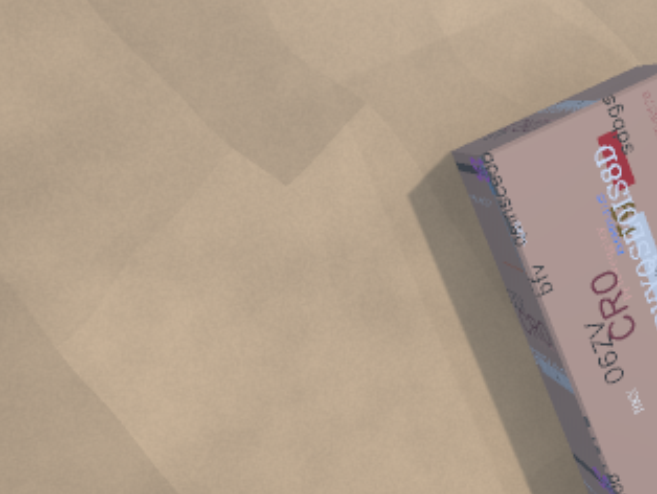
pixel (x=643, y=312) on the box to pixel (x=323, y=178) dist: 3 inches
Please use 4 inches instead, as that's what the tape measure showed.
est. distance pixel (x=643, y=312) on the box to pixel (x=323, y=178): 4 inches
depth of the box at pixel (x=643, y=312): 10 inches
